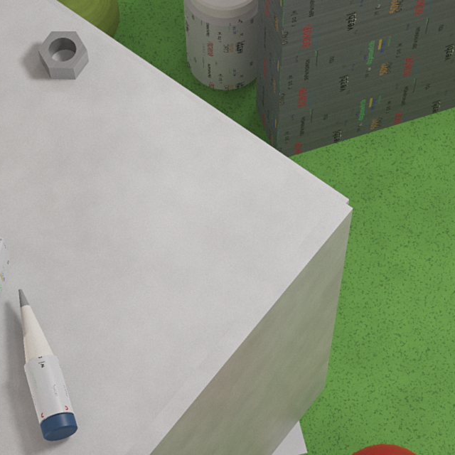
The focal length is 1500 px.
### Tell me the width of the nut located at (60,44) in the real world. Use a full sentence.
The width across the nut located at (60,44) works out to 29 millimeters.

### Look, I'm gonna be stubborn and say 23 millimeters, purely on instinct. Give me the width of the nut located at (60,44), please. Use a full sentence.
Edge to edge, the nut located at (60,44) spans 29 millimeters.

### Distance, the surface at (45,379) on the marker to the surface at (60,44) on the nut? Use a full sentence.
The surface at (45,379) on the marker and the surface at (60,44) on the nut are 219 millimeters apart.

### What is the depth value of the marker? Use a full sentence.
In camera coordinates, the marker has a depth of 808 millimeters.

